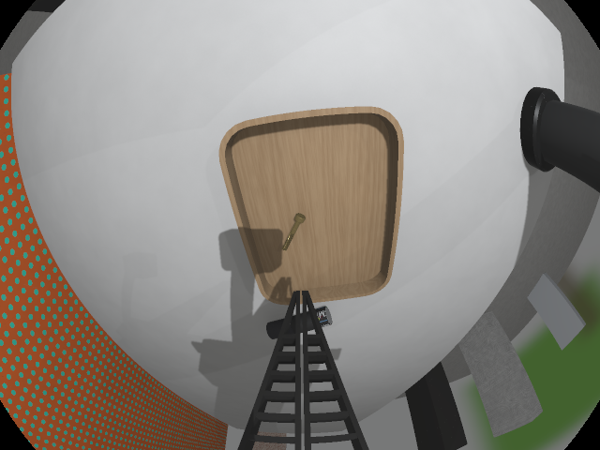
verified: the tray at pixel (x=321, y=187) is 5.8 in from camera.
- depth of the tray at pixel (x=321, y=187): 5.8 in
